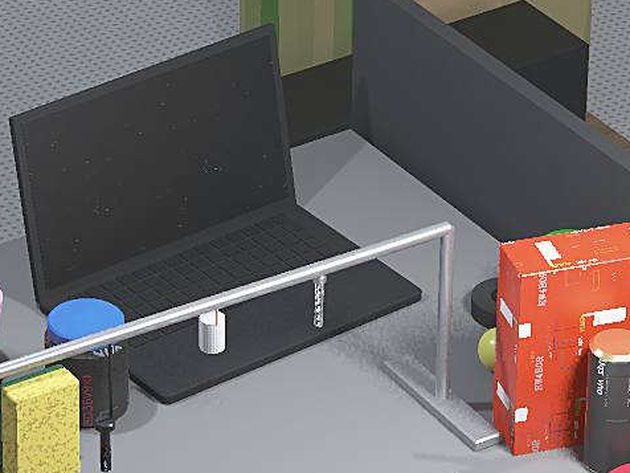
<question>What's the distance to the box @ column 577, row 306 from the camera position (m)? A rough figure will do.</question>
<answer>4m.</answer>
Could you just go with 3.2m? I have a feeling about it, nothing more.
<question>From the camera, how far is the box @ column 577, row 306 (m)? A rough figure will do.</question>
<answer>4m.</answer>
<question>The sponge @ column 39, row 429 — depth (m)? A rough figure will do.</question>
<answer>3.8m.</answer>
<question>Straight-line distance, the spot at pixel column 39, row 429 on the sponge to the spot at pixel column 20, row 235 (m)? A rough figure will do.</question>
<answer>2.3m.</answer>
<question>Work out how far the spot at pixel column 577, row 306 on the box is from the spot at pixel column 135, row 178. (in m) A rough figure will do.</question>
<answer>0.5m.</answer>
